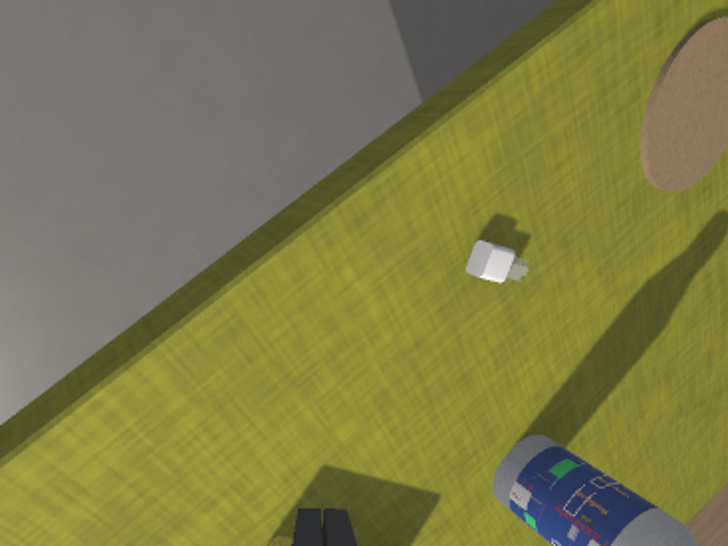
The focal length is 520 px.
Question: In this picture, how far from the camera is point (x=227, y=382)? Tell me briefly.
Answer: Approximately 0.217 m.

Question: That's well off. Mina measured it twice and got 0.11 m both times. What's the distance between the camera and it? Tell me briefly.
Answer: It's 0.11 m.

